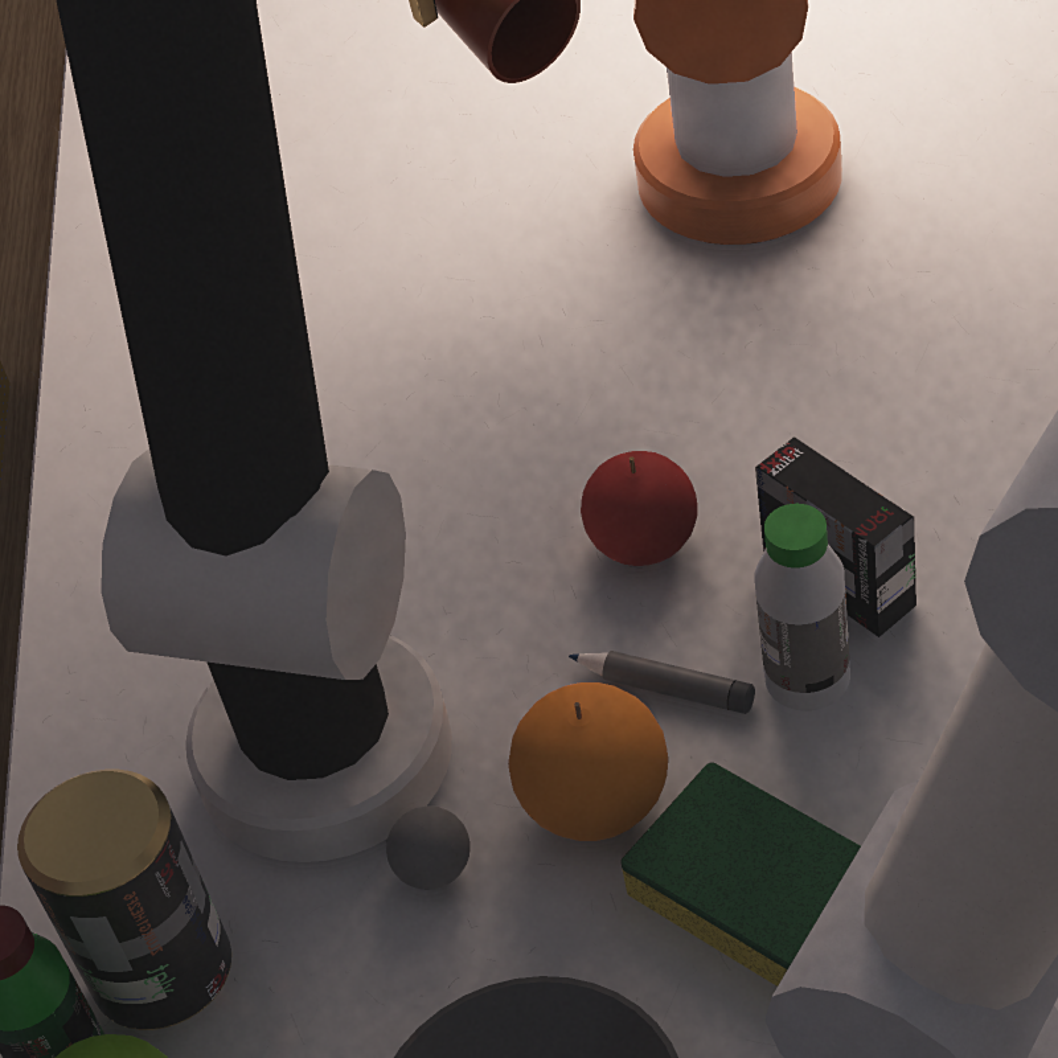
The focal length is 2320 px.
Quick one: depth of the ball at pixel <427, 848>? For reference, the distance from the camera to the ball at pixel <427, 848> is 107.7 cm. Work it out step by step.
Depth = 107.7 cm (from the question)
Answer: 107.7 cm
